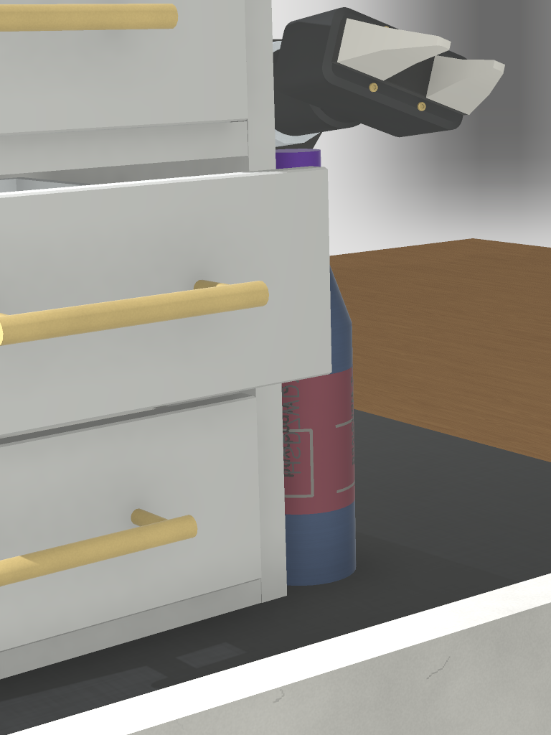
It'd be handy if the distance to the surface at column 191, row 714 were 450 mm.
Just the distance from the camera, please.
It's about 426 mm away.

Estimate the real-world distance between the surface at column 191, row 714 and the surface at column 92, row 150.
roughly 357 mm

